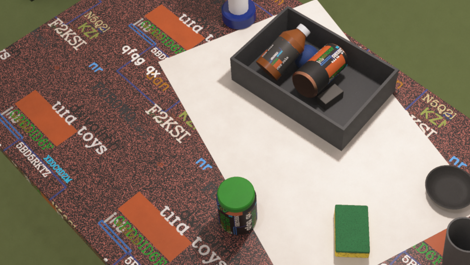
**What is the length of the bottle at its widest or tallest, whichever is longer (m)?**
0.13

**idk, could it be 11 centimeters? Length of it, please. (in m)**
0.13

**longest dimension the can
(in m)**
0.13

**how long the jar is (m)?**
0.11

